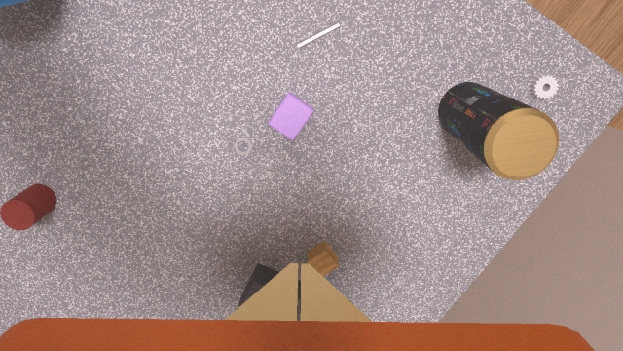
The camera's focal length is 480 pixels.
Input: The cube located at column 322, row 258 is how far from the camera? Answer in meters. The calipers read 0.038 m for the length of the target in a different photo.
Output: Roughly 0.491 metres.
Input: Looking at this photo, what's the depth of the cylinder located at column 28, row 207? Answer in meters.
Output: Roughly 0.447 metres.
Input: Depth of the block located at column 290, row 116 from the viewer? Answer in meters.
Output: Roughly 0.449 metres.
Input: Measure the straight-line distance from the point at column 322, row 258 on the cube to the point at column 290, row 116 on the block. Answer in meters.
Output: Roughly 0.149 metres.
